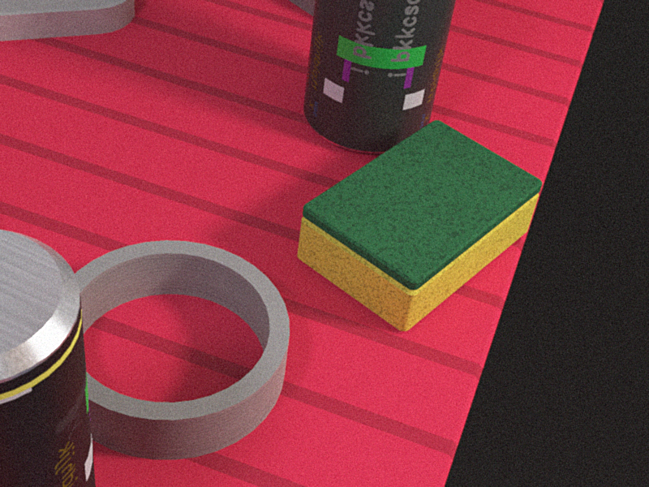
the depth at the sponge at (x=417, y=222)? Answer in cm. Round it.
44 centimetres
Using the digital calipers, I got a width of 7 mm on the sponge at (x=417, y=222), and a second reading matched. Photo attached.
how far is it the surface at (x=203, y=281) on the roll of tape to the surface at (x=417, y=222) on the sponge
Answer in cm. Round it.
9 centimetres
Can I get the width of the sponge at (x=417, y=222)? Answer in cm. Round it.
Roughly 7 centimetres. The 7 mm figure must have the wrong number or unit.
